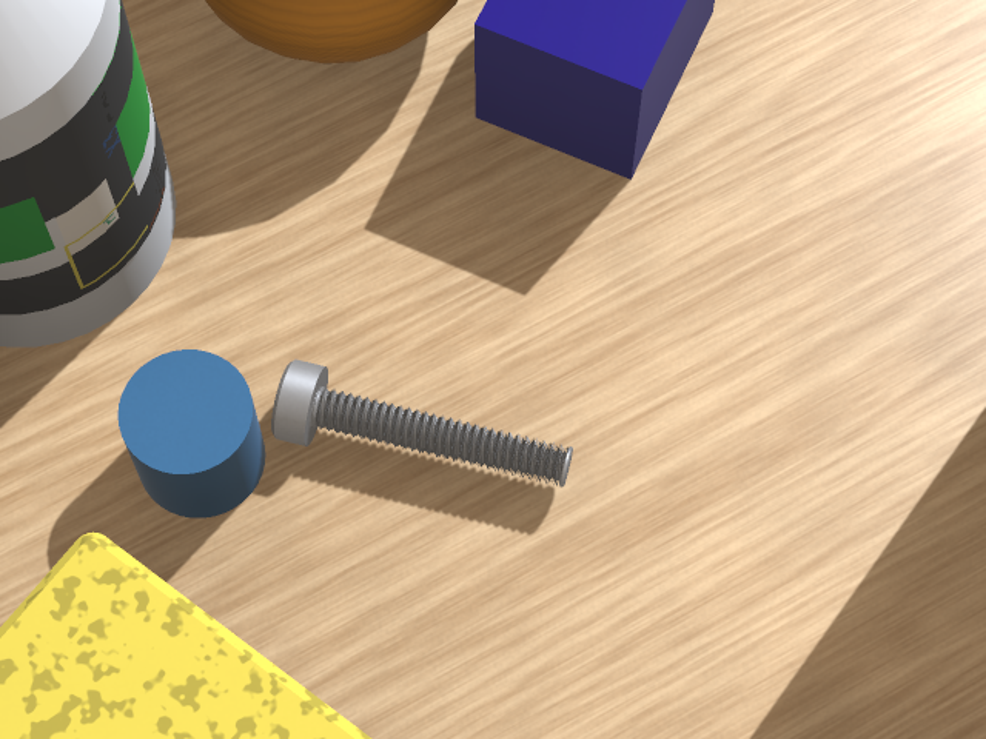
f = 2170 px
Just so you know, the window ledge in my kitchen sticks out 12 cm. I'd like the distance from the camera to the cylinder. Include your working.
Physical span ≈ 2.3 cm
Edges: (133, 459), (253, 407)
Apparent span = √((253 − 133)² + (459 − 407)²) = 131 px
Depth = focal length × physical span ÷ apparent span = 2170 × 2.3 ÷ 131 = 38.1 cm
